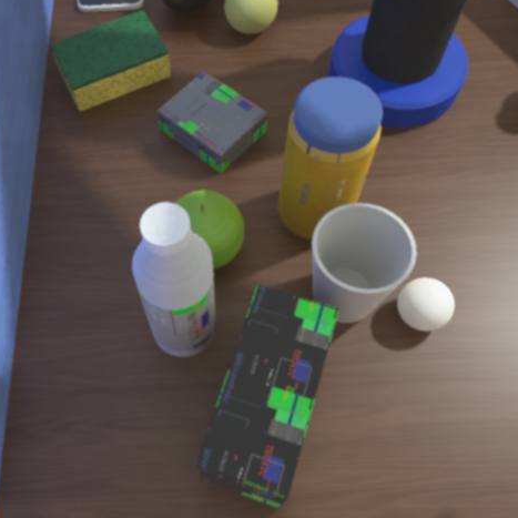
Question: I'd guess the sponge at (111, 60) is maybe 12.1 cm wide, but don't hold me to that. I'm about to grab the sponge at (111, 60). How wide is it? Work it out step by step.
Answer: Distance ≈ 63.6 cm
Endpoints: (100, 25), (126, 93)
Apparent size = √((126 - 100)² + (93 - 25)²) = 73 px
Focal length ≈ 610 px
True size = distance · apparent size / focal length = 63.6 · 73 / 610 = 7.6 cm
